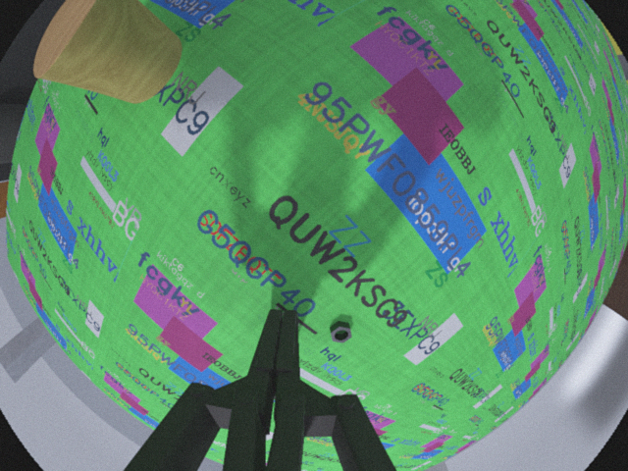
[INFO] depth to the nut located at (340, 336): 102 millimeters
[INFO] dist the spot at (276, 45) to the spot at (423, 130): 71 millimeters
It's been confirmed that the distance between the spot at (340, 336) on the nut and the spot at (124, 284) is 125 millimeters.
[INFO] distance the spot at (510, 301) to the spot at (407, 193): 118 millimeters
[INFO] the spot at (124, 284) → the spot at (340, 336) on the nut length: 125 millimeters
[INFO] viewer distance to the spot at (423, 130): 79 millimeters
